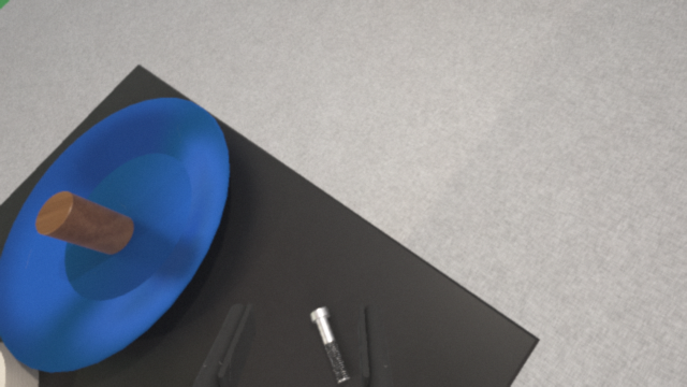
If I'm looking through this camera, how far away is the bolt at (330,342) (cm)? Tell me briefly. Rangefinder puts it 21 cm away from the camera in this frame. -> 21 cm.
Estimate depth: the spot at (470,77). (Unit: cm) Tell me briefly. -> 115.3 cm.
